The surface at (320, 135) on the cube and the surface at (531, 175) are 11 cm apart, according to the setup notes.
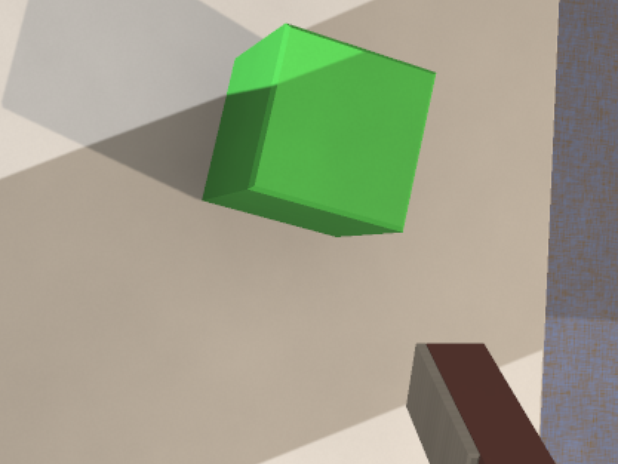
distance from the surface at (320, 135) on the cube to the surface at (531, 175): 11 cm
